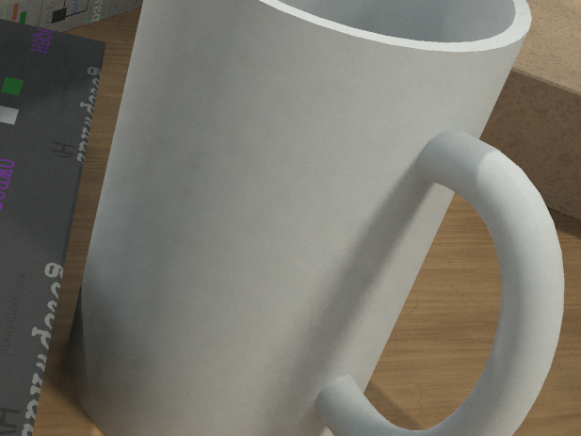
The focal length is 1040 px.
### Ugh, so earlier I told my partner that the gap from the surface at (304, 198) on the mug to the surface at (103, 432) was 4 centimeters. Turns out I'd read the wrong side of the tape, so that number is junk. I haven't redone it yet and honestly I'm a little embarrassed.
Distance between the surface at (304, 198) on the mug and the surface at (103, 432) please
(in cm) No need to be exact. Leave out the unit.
8

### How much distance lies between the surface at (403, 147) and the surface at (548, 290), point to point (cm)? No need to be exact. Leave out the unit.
3

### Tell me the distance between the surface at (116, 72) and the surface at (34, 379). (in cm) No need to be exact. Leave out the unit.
19

